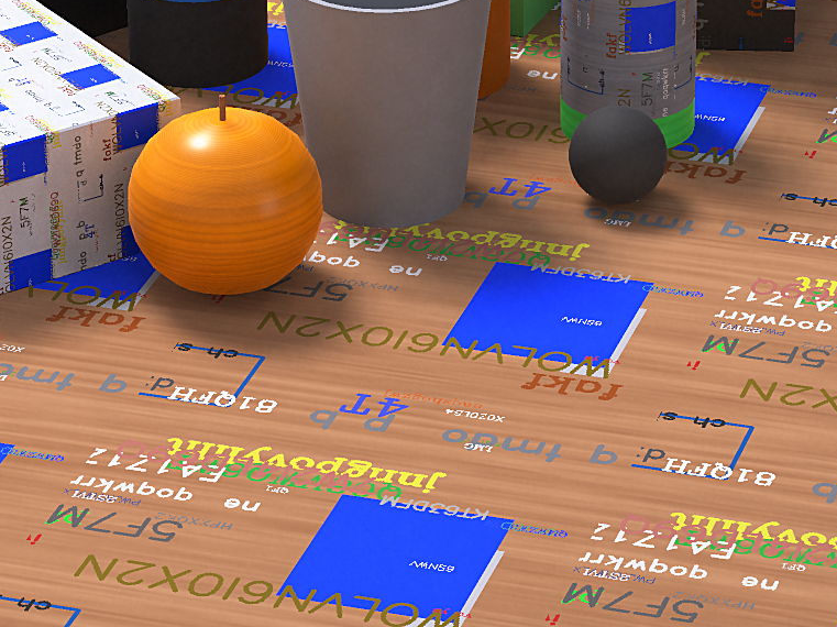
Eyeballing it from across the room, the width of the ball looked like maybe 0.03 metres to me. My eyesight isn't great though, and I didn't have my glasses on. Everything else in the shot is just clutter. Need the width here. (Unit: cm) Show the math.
Depth ≈ 186.4 cm
Opposite edges: (575, 176), (661, 132)
Size in pixels = √((661 - 575)² + (176 - 132)²) = 97 px
Focal length ≈ 4650 px
Physical size = depth × size in pixels / focal length = 186.4 × 97 / 4650 = 3.9 cm
